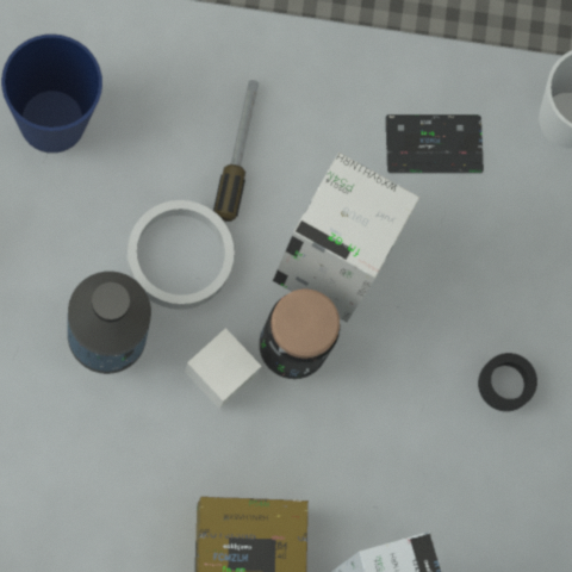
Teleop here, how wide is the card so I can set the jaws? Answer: Around 0.05 m.
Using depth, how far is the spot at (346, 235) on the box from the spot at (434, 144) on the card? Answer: Around 0.25 m.
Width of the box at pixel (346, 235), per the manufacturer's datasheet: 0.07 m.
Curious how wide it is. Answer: 0.07 m.
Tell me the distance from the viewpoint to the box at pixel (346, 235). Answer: Around 1.71 m.
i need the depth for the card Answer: Around 1.91 m.
